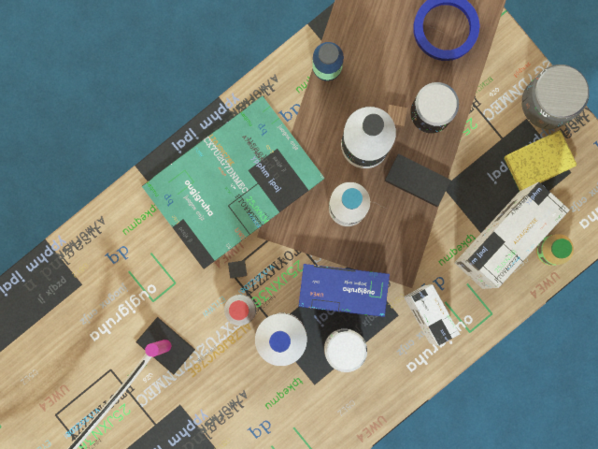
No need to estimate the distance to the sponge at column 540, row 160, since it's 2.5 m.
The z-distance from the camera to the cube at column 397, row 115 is 2.51 m.
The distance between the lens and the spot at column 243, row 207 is 2.52 m.
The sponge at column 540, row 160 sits 2.5 m from the camera.
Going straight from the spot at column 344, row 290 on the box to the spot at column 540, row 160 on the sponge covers 0.36 m.
